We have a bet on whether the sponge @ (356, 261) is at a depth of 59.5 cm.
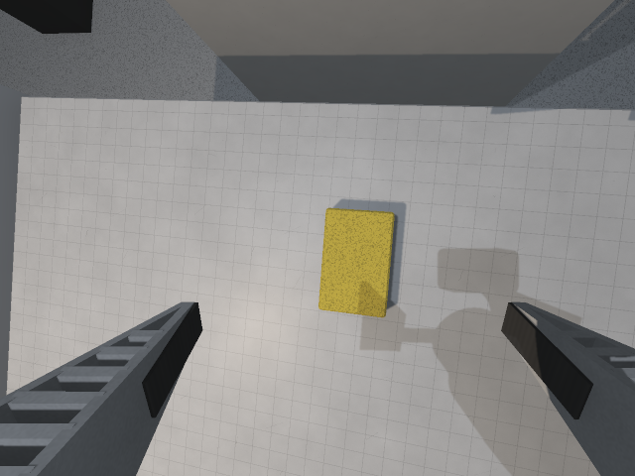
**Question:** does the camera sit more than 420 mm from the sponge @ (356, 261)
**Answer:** No.

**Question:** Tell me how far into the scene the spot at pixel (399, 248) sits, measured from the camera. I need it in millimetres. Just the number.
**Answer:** 354

